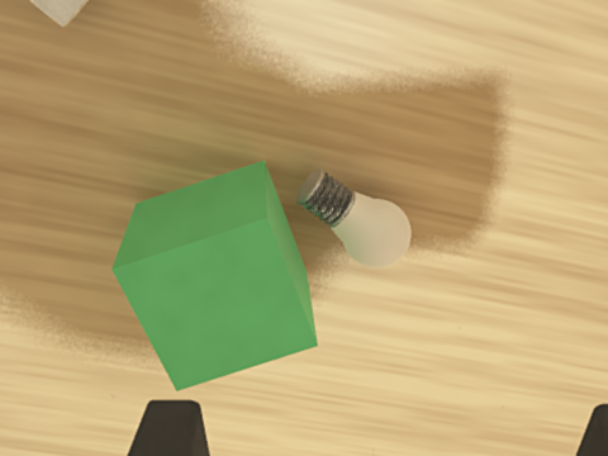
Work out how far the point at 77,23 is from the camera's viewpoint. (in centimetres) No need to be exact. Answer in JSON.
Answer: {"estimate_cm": 21}
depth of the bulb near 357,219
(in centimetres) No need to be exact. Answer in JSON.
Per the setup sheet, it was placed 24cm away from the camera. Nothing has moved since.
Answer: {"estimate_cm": 24}
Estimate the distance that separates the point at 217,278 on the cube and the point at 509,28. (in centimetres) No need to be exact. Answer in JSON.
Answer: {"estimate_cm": 13}
